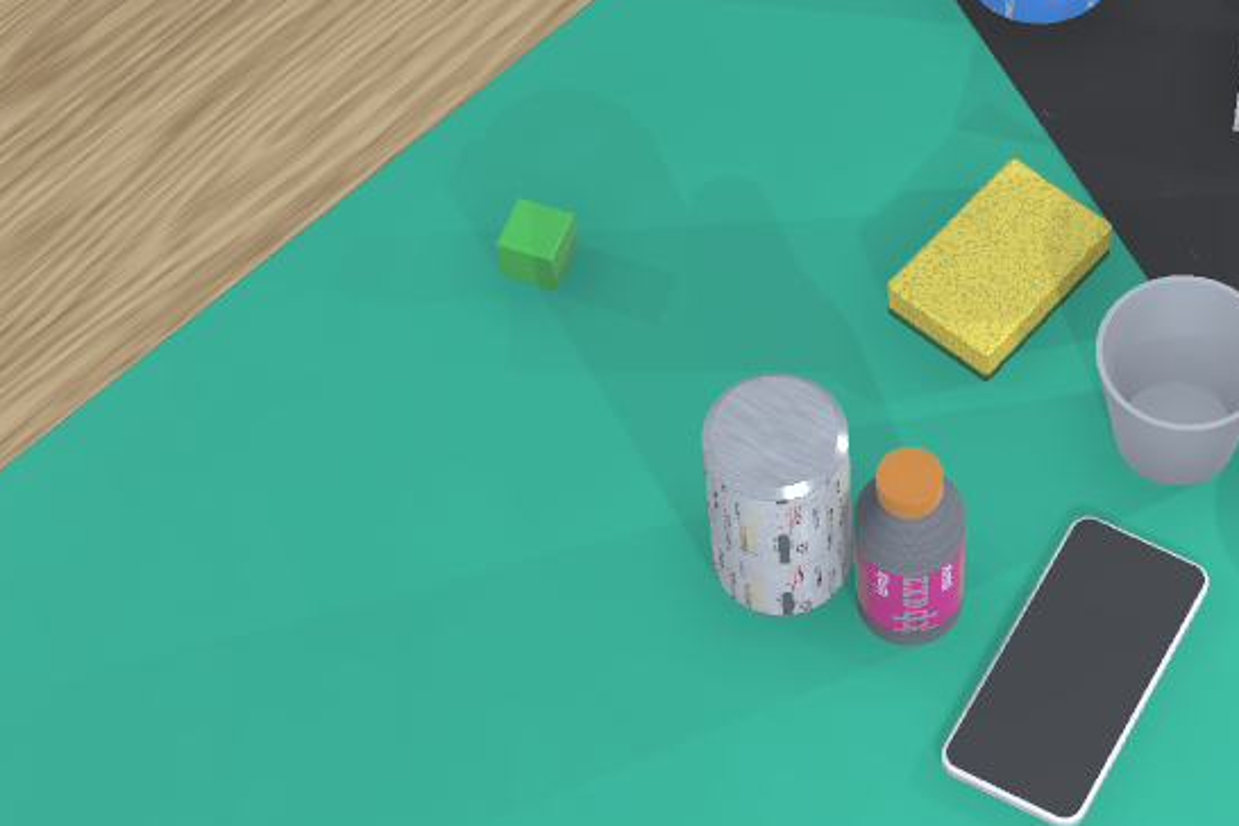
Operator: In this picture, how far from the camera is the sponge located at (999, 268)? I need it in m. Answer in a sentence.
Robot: That's 1.83 m.
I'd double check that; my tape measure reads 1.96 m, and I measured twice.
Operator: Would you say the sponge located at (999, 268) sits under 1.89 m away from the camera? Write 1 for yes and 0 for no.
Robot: 0
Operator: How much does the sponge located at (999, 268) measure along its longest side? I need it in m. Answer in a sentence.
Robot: It's 0.11 m long.
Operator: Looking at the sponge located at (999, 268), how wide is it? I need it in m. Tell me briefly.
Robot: 0.07 m wide.
